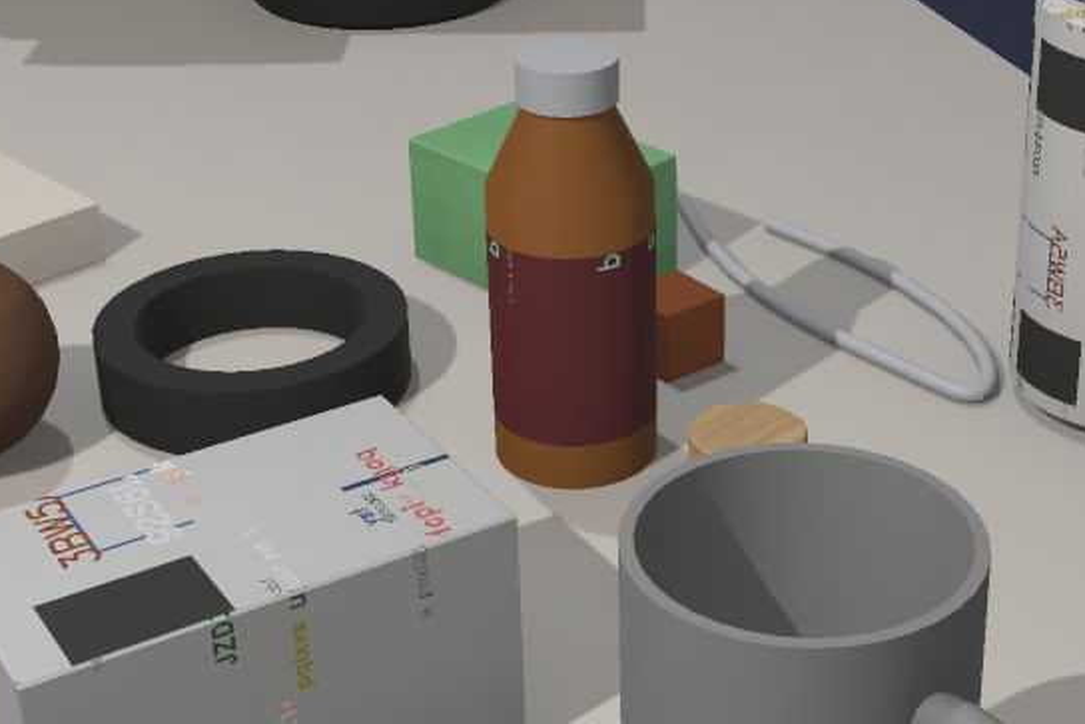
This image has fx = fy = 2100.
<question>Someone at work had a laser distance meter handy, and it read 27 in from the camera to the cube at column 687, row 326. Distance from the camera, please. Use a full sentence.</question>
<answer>The z-distance from the camera to the cube at column 687, row 326 is 27 in.</answer>
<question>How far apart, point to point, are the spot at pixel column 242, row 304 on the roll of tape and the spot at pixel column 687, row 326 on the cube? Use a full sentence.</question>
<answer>The segment joining the spot at pixel column 242, row 304 on the roll of tape and the spot at pixel column 687, row 326 on the cube has a length of 6.2 in.</answer>
